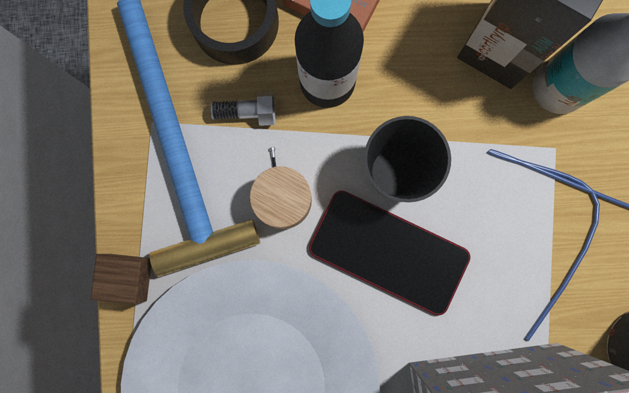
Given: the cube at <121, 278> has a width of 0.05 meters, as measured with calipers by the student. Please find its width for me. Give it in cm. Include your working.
Actual span ≈ 5.0 cm (as stated)
No estimate is needed, so the answer is 5.0 cm.
